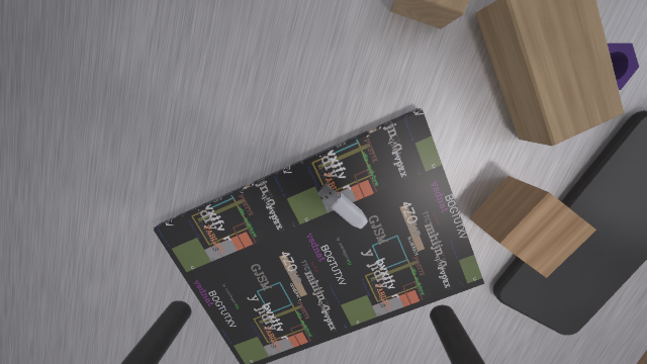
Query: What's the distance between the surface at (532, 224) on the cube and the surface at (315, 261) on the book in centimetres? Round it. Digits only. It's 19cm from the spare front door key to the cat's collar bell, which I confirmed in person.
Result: 14
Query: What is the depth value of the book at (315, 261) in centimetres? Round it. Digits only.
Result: 21
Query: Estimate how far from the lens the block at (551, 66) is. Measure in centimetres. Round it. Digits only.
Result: 16
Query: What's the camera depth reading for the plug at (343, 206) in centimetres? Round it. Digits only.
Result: 19
